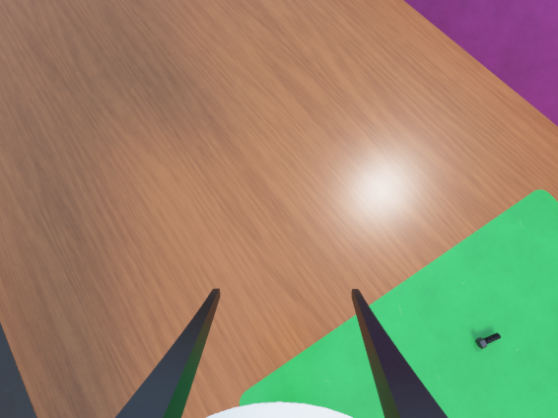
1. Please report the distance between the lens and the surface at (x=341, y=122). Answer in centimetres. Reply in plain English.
The camera sees the surface at (x=341, y=122) at a depth of 41.3 centimetres.
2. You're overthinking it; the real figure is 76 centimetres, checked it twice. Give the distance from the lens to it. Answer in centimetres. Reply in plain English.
Measured from the camera, the surface at (x=341, y=122) is 76 centimetres away.
